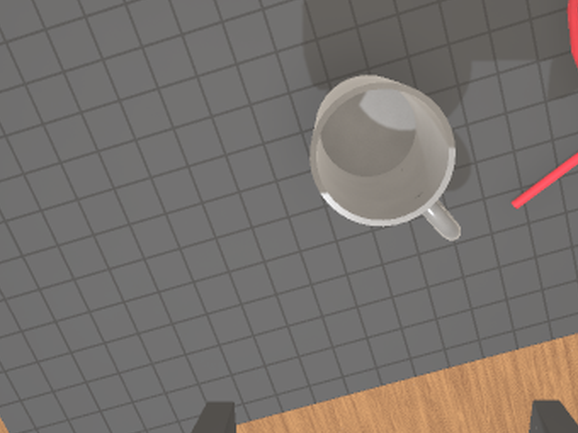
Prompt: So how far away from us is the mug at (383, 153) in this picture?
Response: roughly 334 mm

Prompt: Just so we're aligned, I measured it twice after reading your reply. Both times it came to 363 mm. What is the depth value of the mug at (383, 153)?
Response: 363 mm

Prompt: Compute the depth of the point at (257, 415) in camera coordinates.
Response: roughly 438 mm

